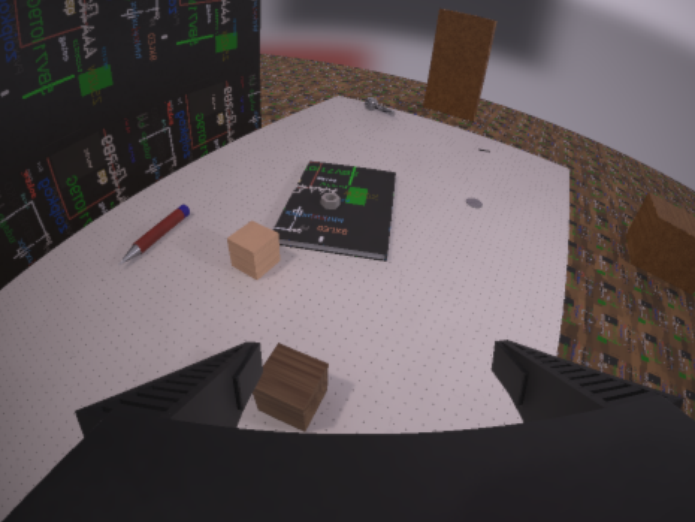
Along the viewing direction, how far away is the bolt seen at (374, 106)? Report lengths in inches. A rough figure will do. 28 inches
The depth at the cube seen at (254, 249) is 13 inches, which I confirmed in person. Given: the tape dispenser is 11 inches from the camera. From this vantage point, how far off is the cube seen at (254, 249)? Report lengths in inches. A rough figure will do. 13 inches
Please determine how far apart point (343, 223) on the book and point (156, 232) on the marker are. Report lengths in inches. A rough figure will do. 8 inches
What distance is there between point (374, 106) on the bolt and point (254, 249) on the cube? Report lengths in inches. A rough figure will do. 21 inches
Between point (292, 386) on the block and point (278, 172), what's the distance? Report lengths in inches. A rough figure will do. 14 inches
